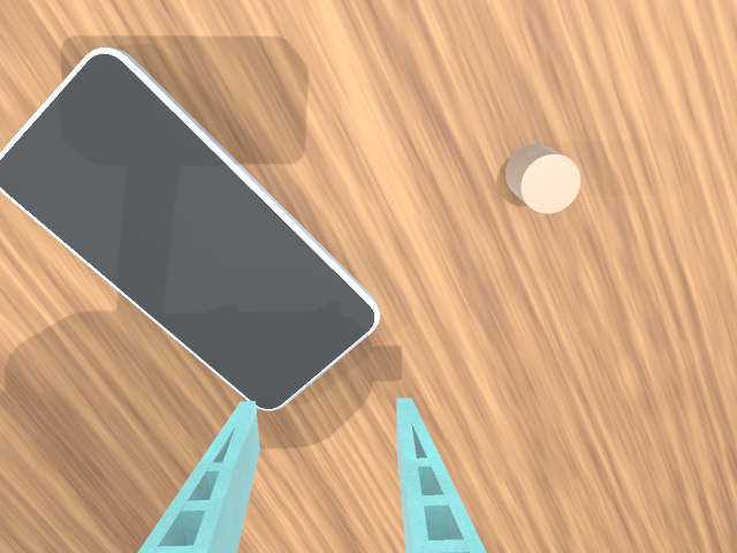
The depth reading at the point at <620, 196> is 248 millimetres.
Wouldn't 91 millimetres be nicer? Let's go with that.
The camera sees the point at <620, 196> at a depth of 248 millimetres.
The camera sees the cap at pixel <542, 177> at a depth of 220 millimetres.
